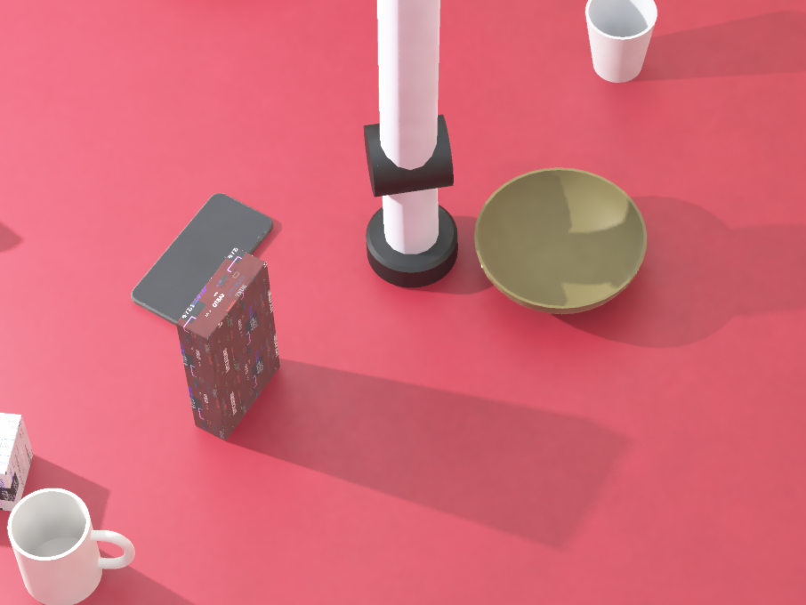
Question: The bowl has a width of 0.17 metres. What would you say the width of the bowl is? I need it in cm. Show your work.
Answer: Physical span: about 17.0 cm (as stated)
So the width is 17.0 cm.
